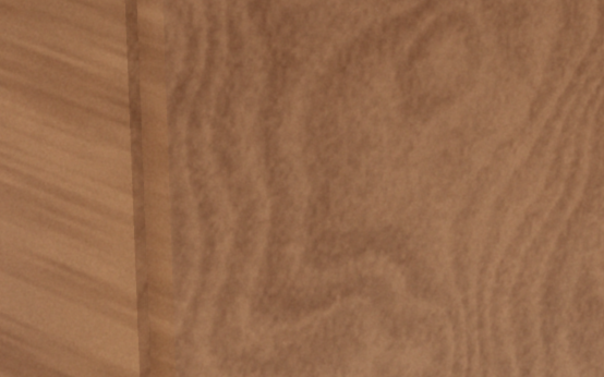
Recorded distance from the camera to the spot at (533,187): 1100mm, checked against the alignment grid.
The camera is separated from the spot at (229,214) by 1001mm.
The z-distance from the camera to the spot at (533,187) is 1100mm.
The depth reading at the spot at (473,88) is 1065mm.
